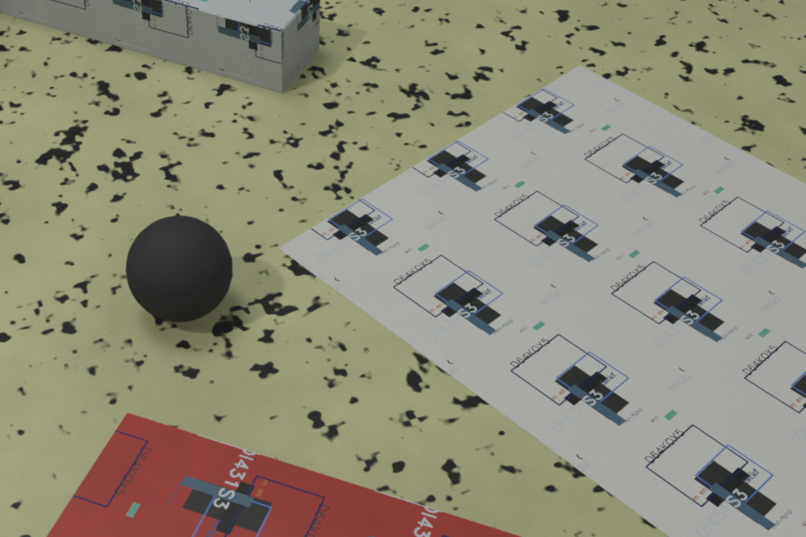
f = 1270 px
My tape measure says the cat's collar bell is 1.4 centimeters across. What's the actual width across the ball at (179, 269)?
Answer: 4.1 centimeters
